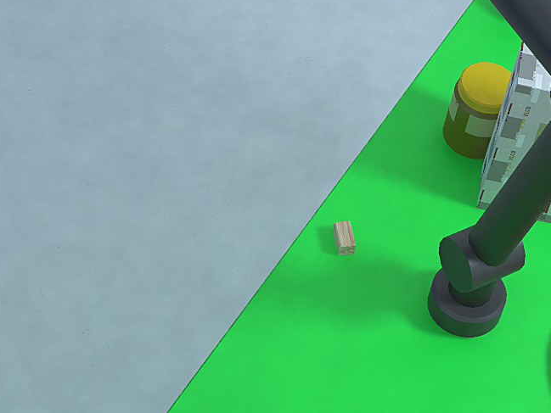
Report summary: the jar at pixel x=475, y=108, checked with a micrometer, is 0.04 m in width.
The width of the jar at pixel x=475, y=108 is 0.04 m.
